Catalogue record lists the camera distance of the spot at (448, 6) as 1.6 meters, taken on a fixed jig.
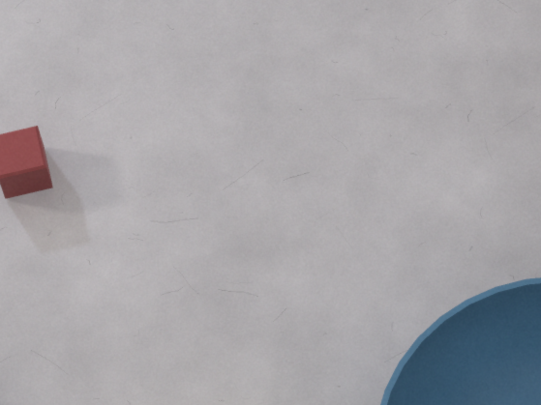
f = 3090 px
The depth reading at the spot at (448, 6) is 1.6 meters.
